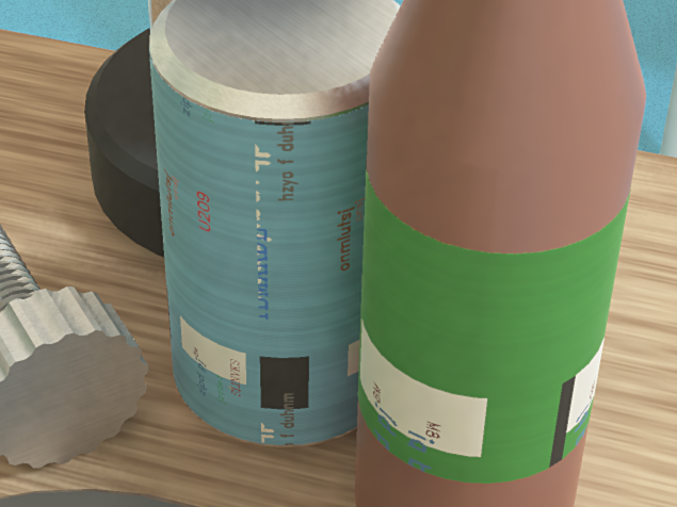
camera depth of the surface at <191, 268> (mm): 417
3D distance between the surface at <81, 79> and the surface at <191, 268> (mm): 188
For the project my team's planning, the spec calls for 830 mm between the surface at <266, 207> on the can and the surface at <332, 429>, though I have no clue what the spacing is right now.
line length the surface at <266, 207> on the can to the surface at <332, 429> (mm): 85
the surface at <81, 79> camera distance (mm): 584
